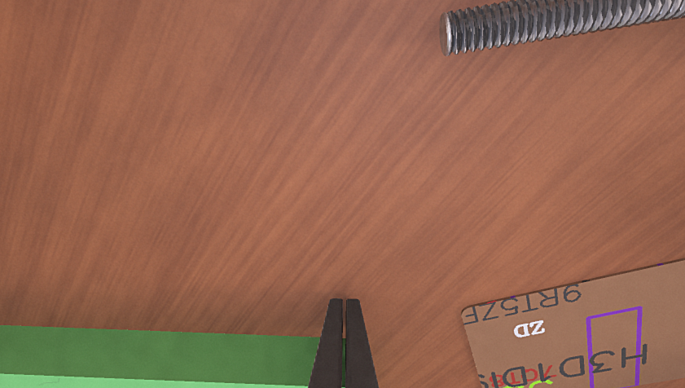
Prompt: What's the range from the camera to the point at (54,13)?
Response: 0.08 meters

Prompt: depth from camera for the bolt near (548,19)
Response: 0.06 meters

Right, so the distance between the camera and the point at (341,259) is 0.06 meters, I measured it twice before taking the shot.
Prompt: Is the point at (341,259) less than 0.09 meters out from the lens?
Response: yes

